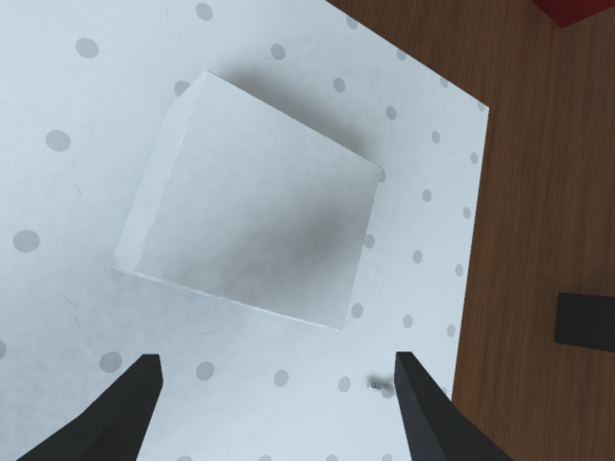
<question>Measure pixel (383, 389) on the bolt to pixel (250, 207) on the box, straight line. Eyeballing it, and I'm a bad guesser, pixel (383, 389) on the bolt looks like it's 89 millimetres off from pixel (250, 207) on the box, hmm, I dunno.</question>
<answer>Approx. 215 millimetres.</answer>
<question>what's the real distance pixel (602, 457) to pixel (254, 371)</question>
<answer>Approx. 2550 millimetres.</answer>
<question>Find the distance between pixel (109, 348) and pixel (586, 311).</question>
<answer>Approx. 2088 millimetres.</answer>
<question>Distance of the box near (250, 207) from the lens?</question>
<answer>Approx. 227 millimetres.</answer>
